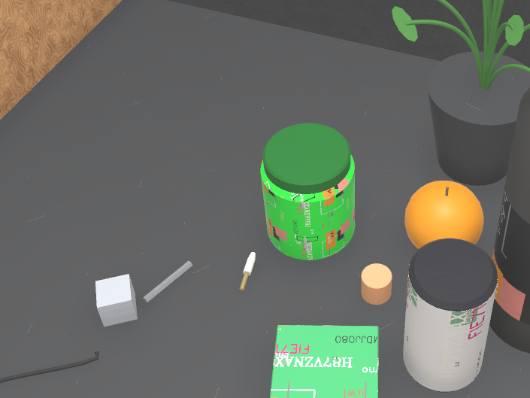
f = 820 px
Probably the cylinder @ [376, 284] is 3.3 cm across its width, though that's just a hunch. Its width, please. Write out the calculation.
Distance from the camera ≈ 71.2 cm
Opposite edges: (361, 284), (391, 284)
Span in the image = 391 − 361 = 30 px
Actual span = distance from the camera × span in the image / focal length = 71.2 × 30 / 820 = 2.6 cm
